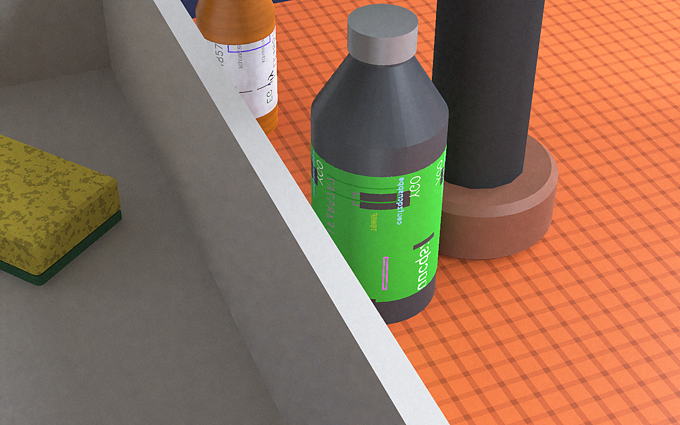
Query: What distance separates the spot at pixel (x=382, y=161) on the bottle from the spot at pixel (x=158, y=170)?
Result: approximately 0.195m
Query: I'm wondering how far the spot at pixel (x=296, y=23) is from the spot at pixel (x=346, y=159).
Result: approximately 0.312m
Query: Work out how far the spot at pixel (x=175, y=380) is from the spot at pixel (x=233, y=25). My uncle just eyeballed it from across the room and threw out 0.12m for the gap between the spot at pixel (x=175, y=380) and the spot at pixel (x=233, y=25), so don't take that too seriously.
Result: approximately 0.209m
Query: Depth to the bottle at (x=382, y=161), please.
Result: approximately 0.494m
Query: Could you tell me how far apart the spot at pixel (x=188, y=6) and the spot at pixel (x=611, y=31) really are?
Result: approximately 1.711m
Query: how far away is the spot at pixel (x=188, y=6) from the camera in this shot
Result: approximately 2.392m
